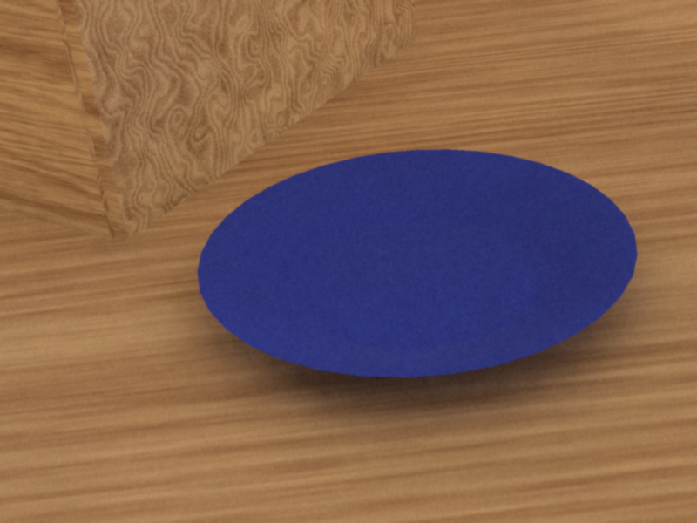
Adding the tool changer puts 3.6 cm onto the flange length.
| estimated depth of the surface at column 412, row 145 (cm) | 61.2 |
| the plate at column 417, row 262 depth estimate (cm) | 49.1 |
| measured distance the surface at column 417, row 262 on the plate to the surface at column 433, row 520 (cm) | 16.3 |
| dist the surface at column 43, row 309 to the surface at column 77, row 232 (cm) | 7.5 |
